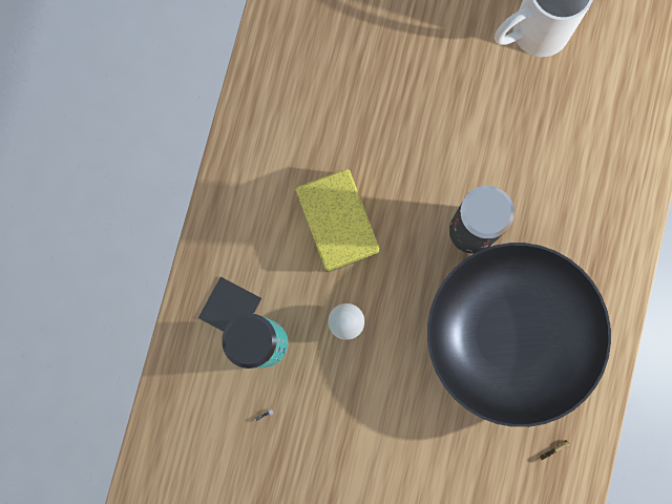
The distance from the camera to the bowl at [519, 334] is 981mm.
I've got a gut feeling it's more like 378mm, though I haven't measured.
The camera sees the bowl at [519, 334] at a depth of 981mm.
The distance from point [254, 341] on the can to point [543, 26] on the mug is 449mm.
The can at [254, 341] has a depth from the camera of 861mm.
